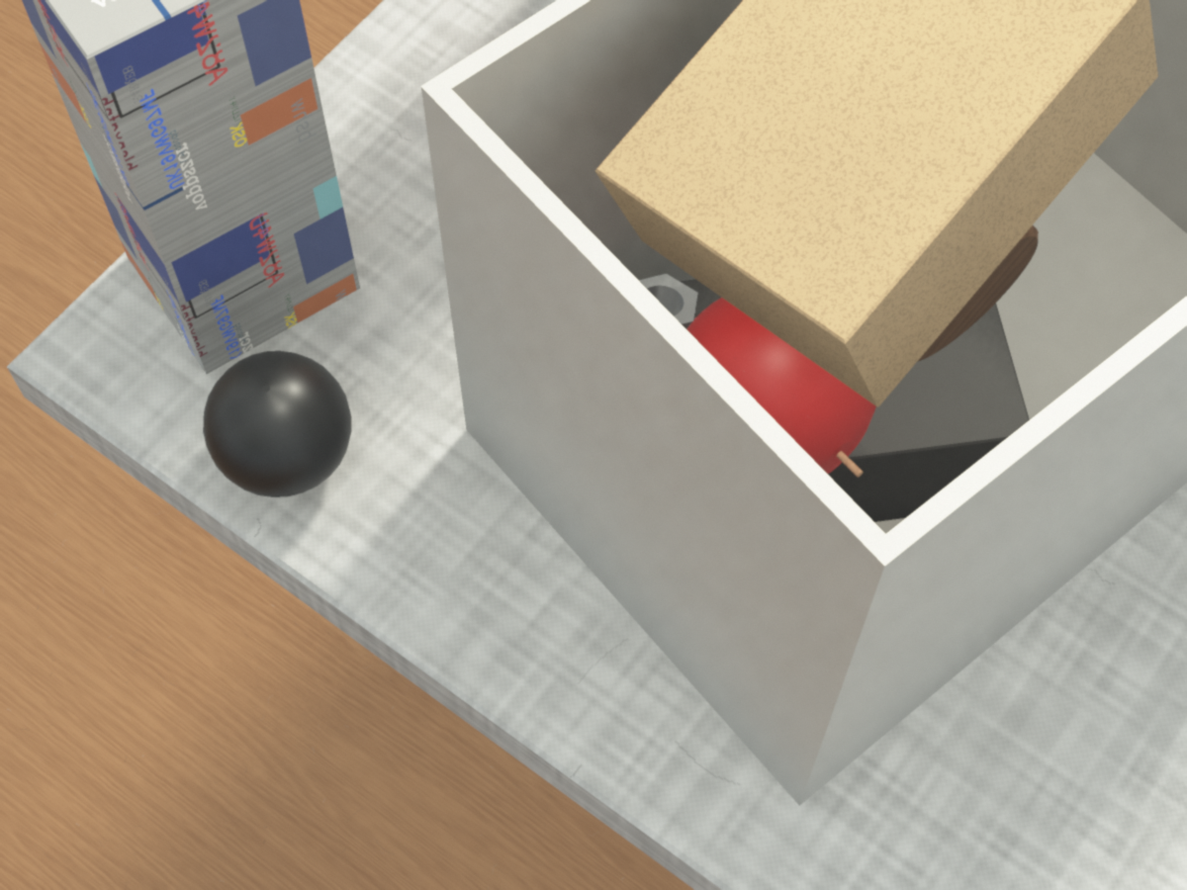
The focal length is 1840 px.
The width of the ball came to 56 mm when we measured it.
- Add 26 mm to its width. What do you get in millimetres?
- 82 mm
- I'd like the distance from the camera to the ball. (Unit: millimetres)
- 689 mm
